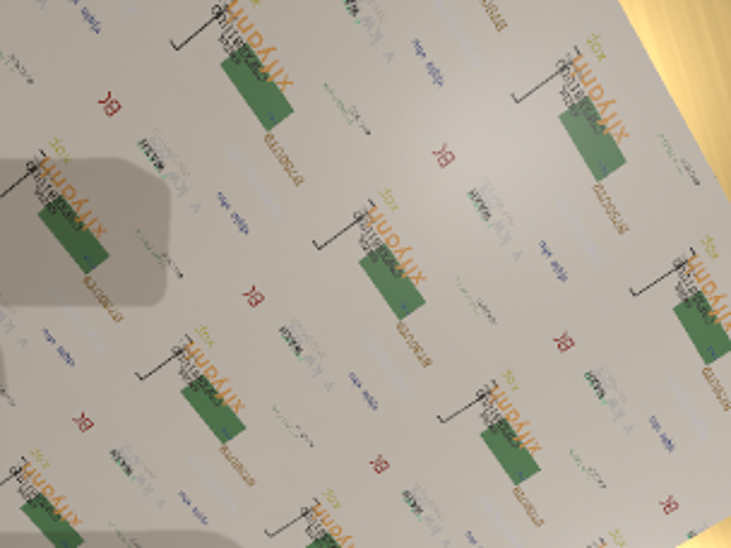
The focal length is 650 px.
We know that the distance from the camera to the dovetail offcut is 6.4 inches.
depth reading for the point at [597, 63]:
6 inches
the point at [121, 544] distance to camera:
5.8 inches
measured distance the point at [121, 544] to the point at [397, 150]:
4.6 inches
